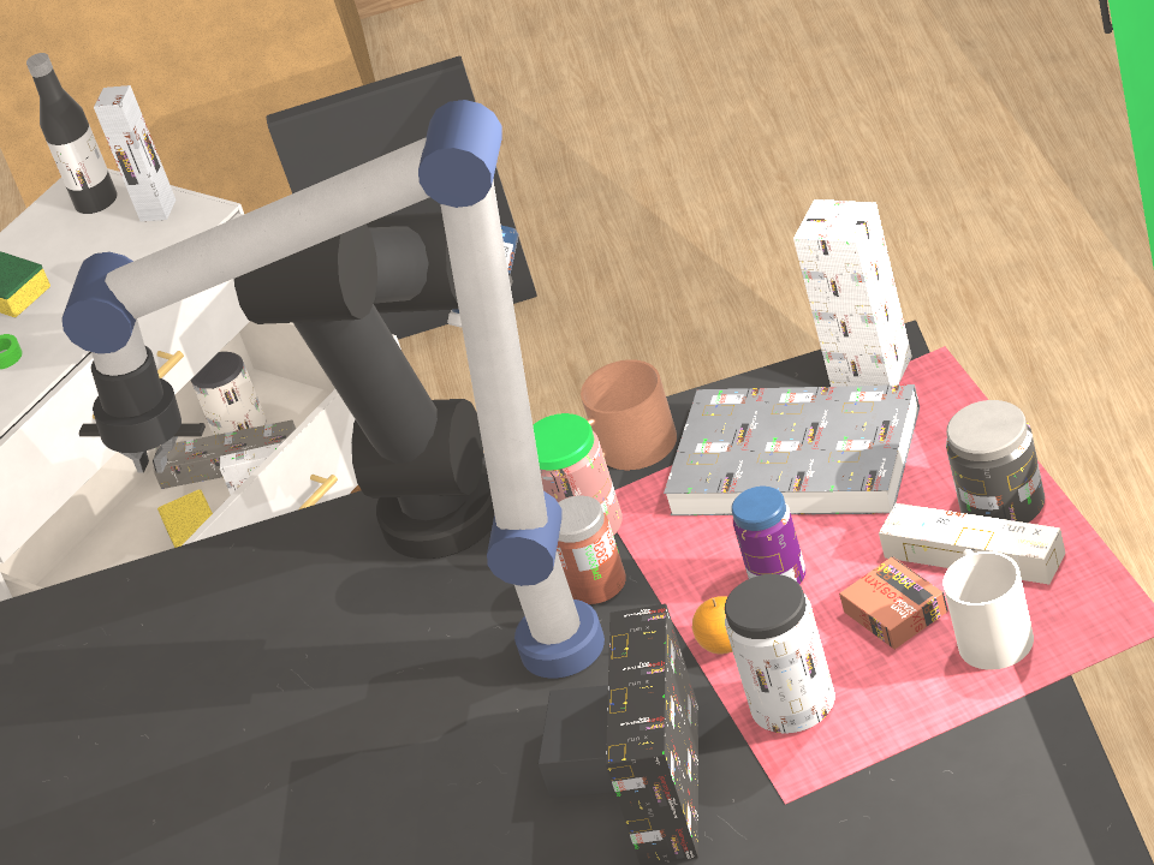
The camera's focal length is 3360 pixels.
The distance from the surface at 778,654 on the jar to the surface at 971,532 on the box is 30cm.
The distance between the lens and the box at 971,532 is 347cm.
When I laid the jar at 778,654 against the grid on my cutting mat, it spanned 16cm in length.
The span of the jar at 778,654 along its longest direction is 16cm.
